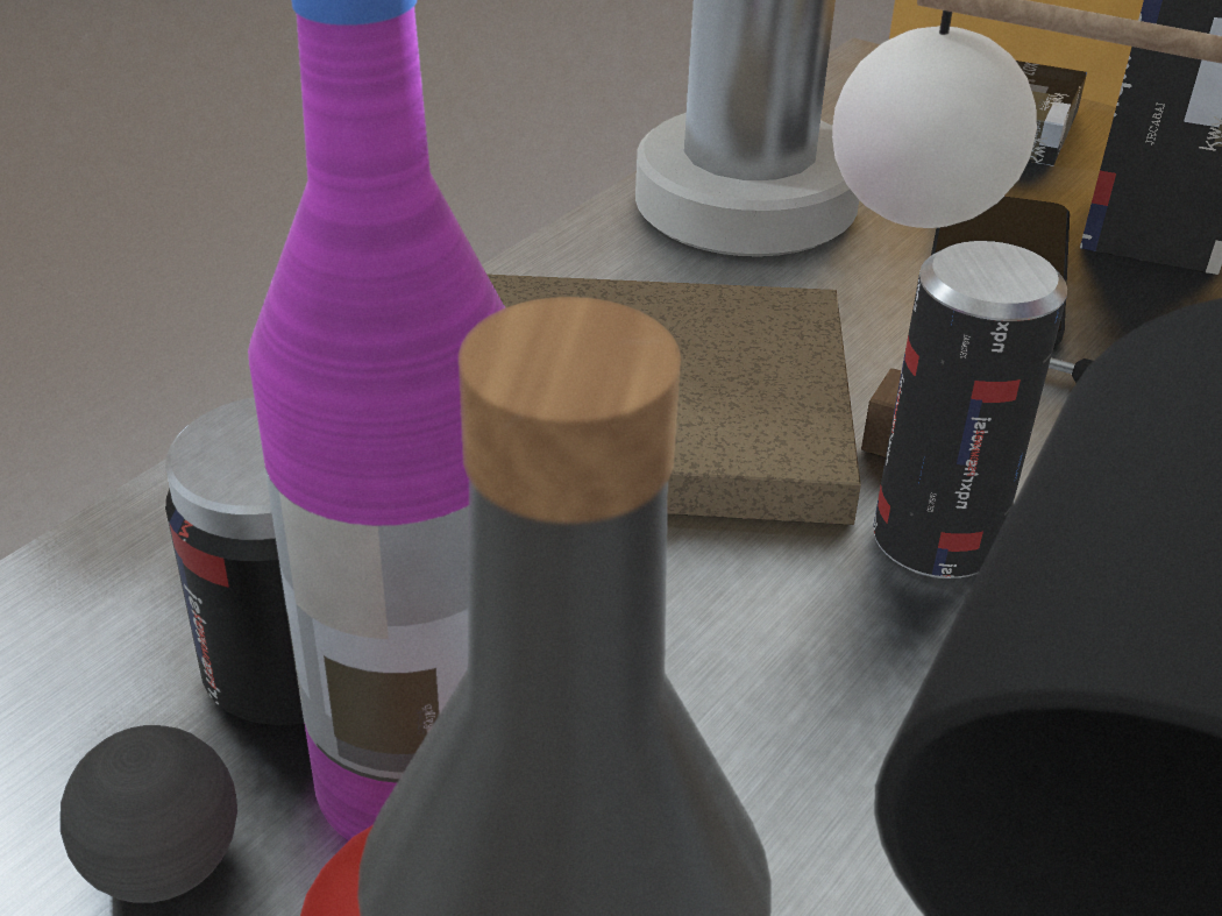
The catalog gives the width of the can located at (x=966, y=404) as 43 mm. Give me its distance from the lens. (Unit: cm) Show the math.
Physical size = 4.3 cm (given)
Opposite edges: (898, 392), (1032, 426)
Size in the image = sqrt((1032 - 898)^2 + (426 - 392)^2) = 138 px
Focal length ≈ 1440 px
Distance from the camera = focal length * physical size / size in the image = 1440 * 4.3 / 138 = 44.9 cm
